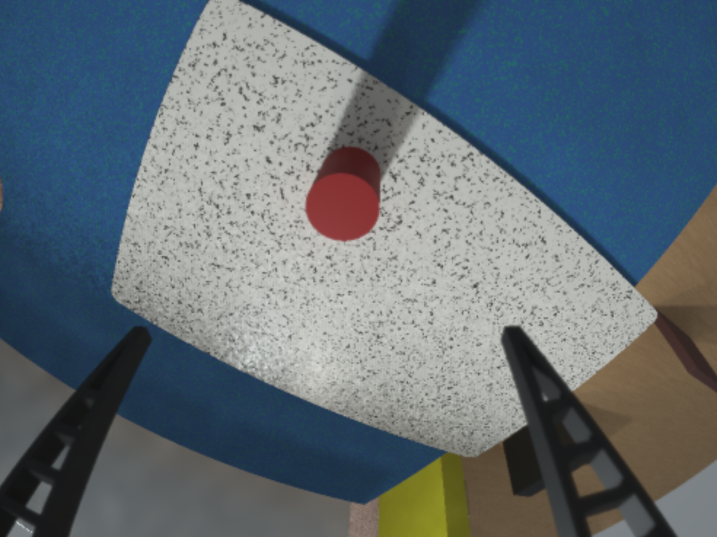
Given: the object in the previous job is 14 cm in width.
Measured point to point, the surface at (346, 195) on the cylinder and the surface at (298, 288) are 11.2 cm apart.
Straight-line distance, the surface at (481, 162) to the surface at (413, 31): 8.6 cm.
